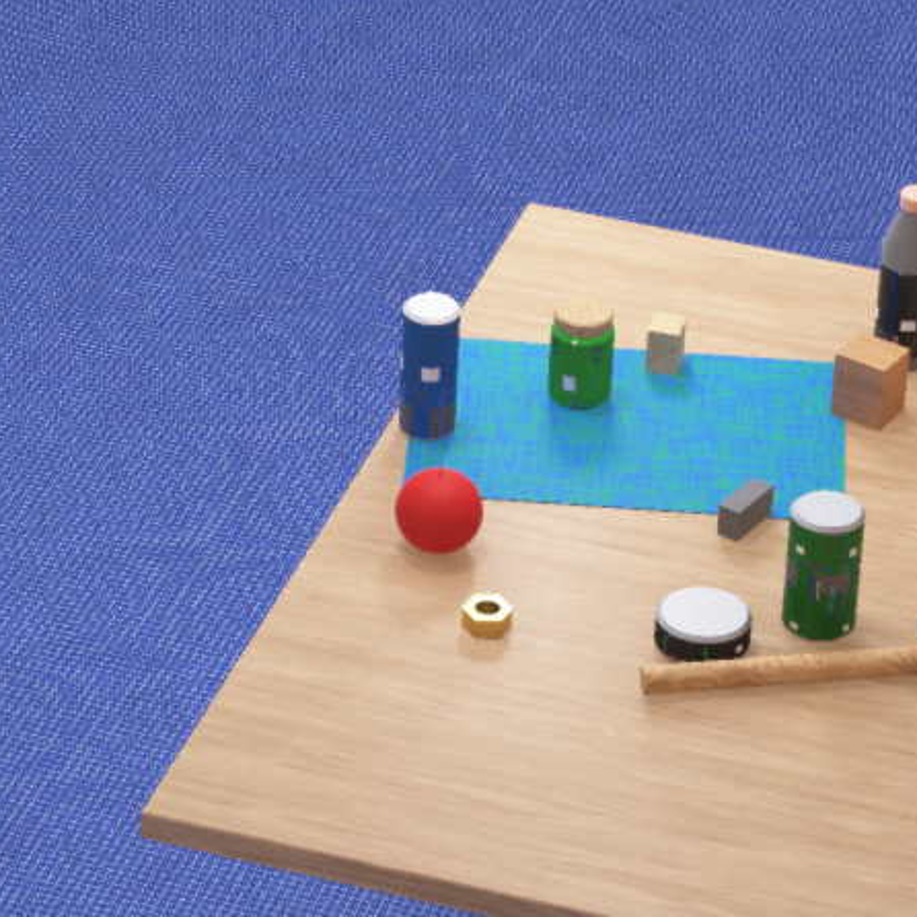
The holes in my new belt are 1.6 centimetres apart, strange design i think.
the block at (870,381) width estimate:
7 centimetres
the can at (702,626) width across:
8 centimetres
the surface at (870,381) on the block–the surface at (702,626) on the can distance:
43 centimetres
